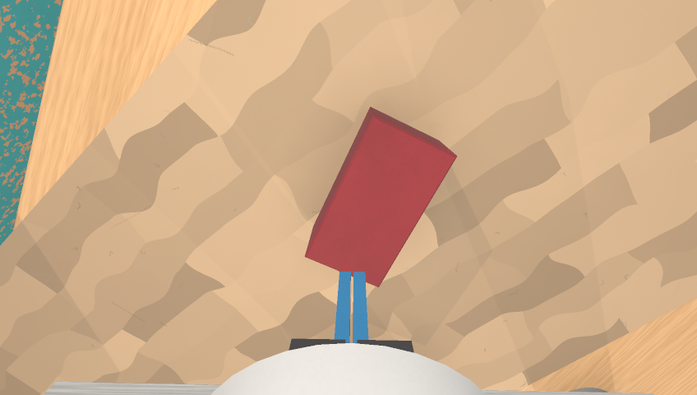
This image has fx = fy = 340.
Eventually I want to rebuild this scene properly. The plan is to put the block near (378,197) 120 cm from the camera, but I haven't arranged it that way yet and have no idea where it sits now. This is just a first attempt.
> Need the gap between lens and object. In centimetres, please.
16.1 cm
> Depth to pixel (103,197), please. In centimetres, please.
20.8 cm
